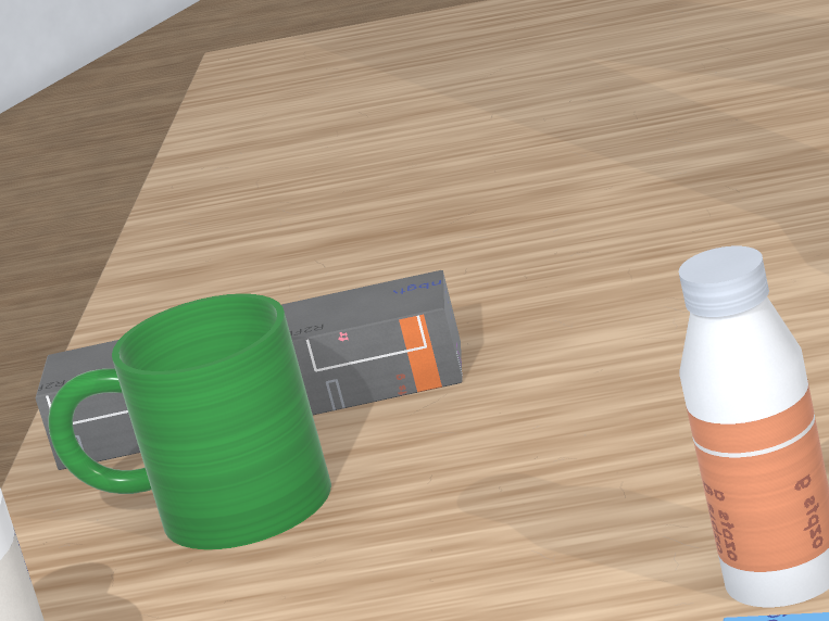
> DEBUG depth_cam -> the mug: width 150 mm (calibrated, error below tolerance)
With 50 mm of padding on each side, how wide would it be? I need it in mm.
250 mm
